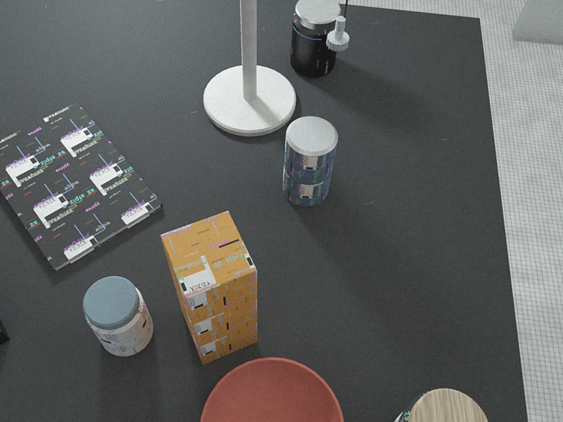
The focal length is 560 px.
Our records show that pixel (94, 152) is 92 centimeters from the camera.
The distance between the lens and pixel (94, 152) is 92 centimeters.
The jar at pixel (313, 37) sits 96.1 centimeters from the camera.
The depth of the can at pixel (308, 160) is 78.8 centimeters.
